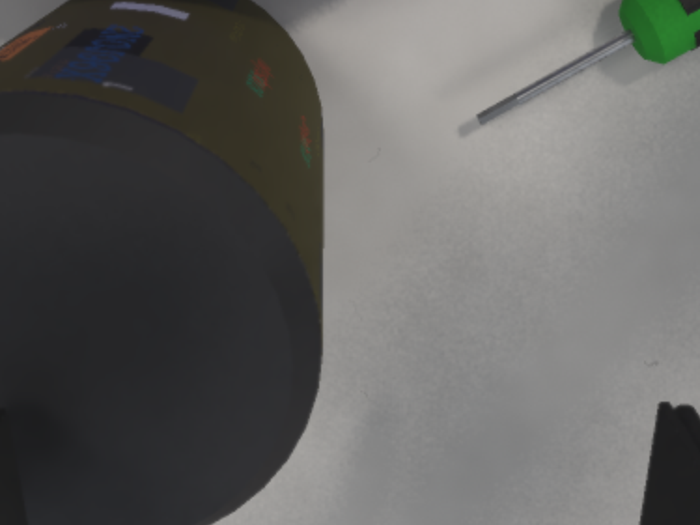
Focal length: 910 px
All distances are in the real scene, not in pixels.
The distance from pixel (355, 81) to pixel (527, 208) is 2.2 in.
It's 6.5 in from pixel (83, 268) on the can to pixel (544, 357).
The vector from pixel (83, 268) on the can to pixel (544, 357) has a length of 6.5 in.
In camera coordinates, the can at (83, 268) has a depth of 4.6 in.
